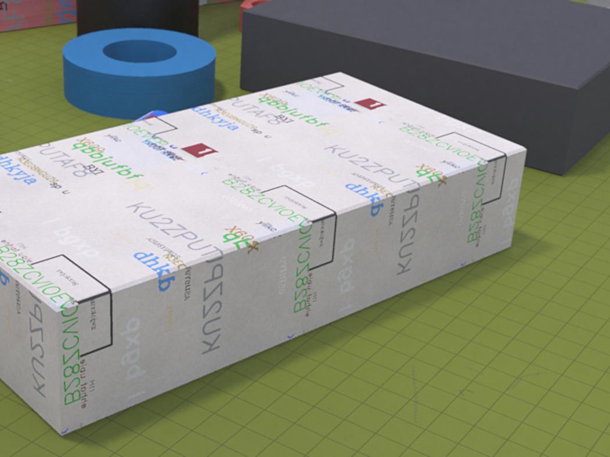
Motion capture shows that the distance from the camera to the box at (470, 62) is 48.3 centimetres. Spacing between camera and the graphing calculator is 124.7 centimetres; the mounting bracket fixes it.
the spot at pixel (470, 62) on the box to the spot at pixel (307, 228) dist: 17.6 centimetres
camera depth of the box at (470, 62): 48.3 centimetres
